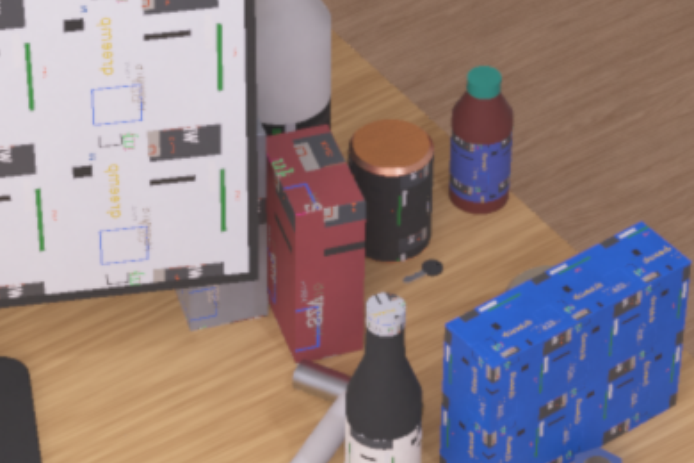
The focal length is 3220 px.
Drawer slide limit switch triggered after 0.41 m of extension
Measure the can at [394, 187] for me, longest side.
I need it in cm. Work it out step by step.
Depth ≈ 280.8 cm
Edge pixels: (391, 120), (391, 262)
Apparent size = 262 - 120 = 142 px
Actual size = depth · apparent size / focal length = 280.8 · 142 / 3220 = 12.4 cm
